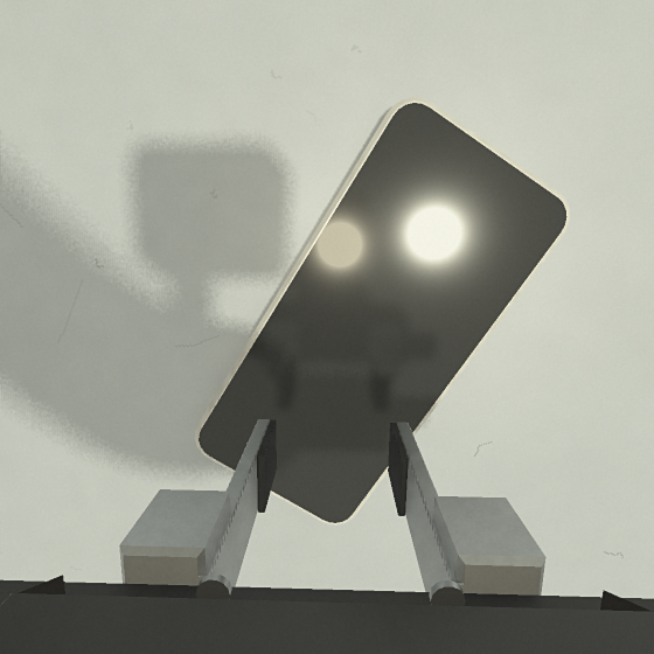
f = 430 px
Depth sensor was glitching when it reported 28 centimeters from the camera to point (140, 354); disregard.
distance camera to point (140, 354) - 15.8 centimeters
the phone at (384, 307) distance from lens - 14.4 centimeters
